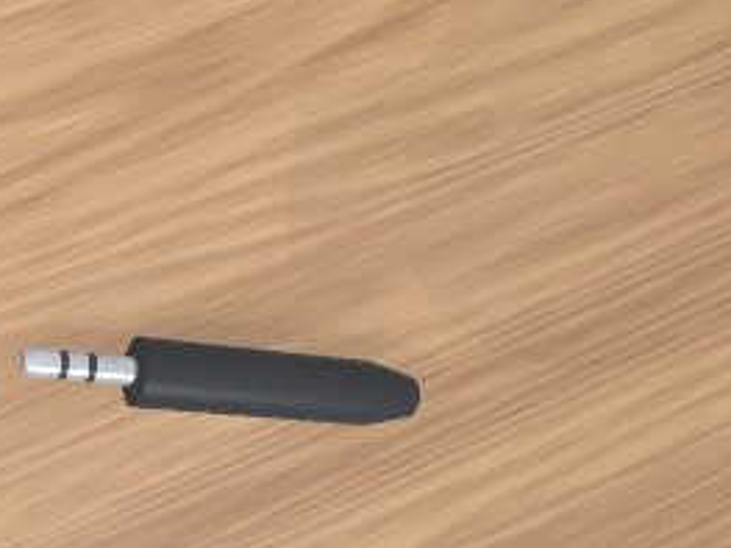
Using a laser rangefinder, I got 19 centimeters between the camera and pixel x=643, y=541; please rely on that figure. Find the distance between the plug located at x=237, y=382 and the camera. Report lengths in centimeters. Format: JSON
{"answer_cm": 13.5}

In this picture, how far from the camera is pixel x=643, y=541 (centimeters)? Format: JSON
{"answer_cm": 19}

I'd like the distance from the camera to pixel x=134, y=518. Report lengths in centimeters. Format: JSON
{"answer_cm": 14.4}

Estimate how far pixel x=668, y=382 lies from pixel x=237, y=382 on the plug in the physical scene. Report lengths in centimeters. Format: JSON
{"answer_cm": 7.7}

